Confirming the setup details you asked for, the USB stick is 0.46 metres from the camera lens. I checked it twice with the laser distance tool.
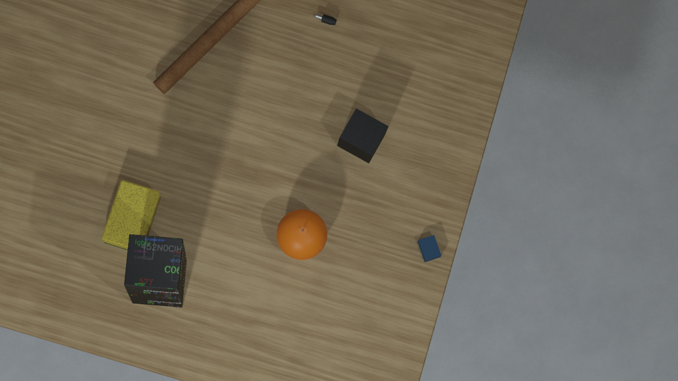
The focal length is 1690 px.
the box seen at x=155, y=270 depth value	2.25 metres.
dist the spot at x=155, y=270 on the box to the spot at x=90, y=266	0.23 metres.
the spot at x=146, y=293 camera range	2.31 metres.
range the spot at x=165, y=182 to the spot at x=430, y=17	0.47 metres.
